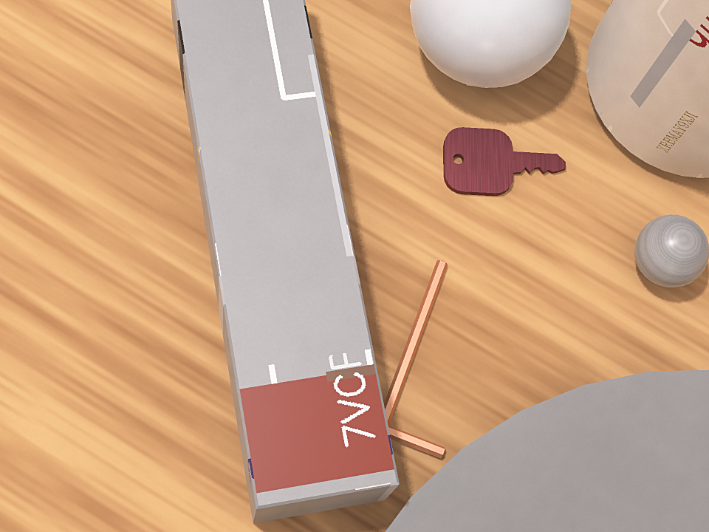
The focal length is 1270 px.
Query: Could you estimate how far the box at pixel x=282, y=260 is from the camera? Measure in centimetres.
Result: Roughly 40.4 centimetres.
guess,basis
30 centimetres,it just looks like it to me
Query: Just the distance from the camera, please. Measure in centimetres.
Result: Roughly 40.4 centimetres.
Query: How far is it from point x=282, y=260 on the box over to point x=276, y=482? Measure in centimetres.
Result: Roughly 7 centimetres.
